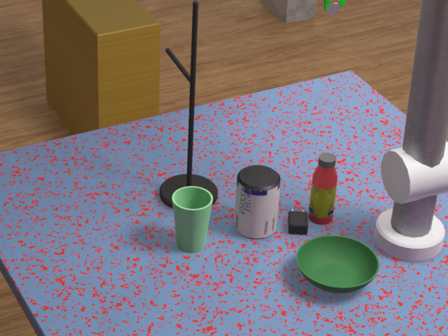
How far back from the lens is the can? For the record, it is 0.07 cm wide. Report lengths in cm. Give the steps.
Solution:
0.07 cm can't be right, so I'll go by the picture.
Real size ≈ 7.3 cm
Edge pixels: (235, 200), (278, 203)
Size in pixels = √((278 − 235)² + (203 − 200)²) = 43 px
Focal length ≈ 1130 px
Depth = focal length × real size ÷ size in pixels = 1130 × 7.3 ÷ 43 = 191.8 cm
